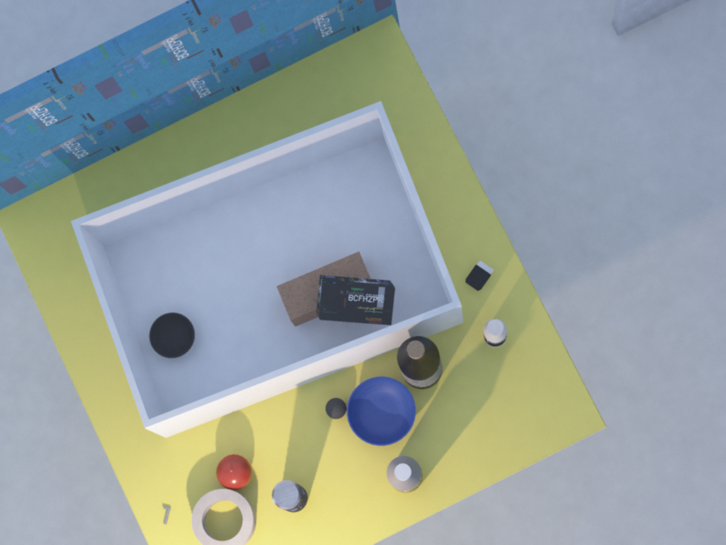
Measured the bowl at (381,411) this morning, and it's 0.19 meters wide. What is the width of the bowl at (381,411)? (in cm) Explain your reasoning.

Actual span: about 19.0 cm (your figure)
Answer: 19.0 cm
